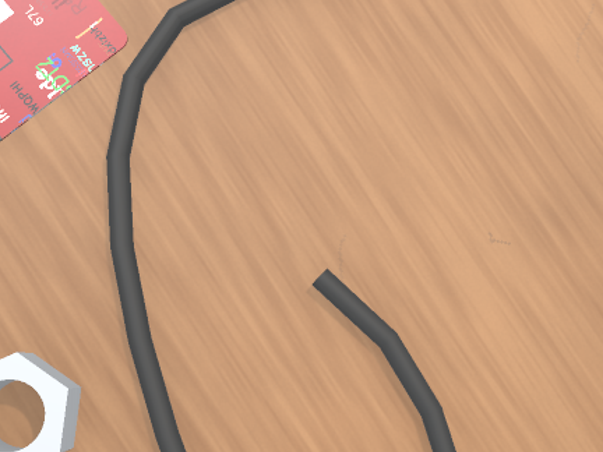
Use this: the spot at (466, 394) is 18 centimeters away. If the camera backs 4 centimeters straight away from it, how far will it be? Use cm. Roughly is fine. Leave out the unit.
22

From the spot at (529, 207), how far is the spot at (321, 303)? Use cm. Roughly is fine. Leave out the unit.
5

